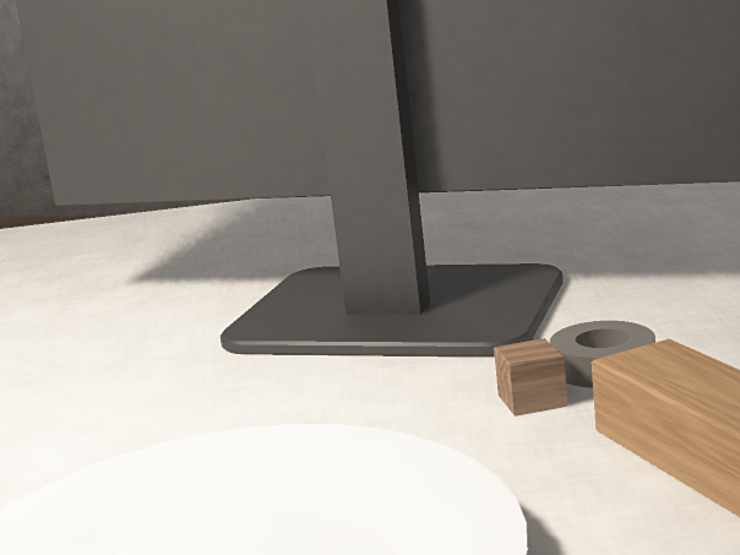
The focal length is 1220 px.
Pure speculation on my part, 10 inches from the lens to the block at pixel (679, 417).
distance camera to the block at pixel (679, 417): 22.7 inches
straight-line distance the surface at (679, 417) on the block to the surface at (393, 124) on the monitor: 12.2 inches
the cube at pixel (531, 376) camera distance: 26.8 inches
